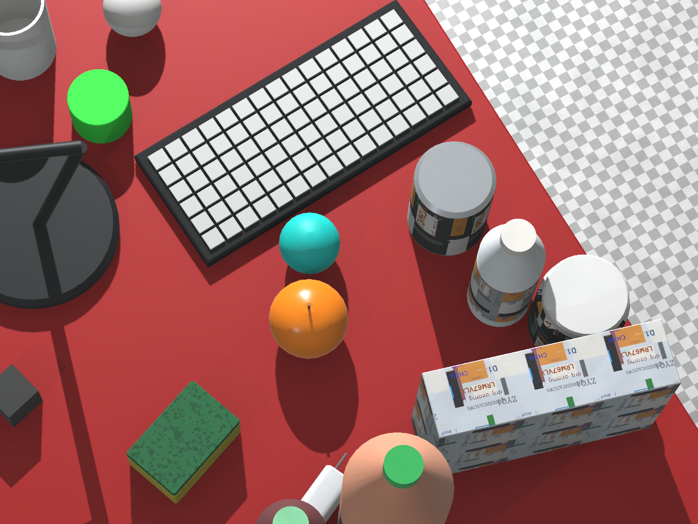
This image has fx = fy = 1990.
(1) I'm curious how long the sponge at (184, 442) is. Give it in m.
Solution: Along its longest axis, the sponge at (184, 442) measures 0.09 m.
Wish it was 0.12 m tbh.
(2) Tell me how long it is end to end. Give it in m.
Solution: The overall length of the sponge at (184, 442) works out to 0.09 m.
